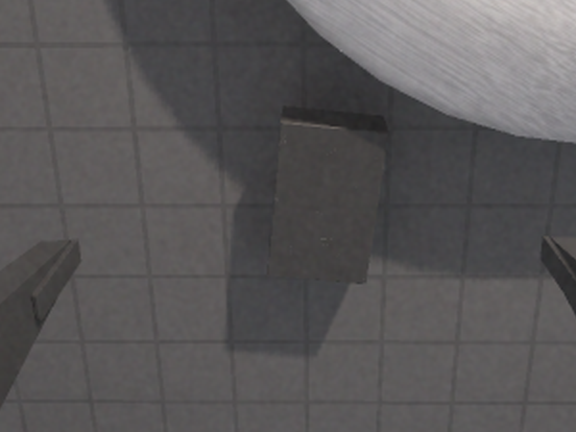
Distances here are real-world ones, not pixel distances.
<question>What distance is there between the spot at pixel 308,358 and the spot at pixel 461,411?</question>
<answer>6.3cm</answer>
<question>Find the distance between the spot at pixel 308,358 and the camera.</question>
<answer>24.3cm</answer>
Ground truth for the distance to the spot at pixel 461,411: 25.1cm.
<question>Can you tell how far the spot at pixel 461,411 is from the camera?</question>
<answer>25.1cm</answer>
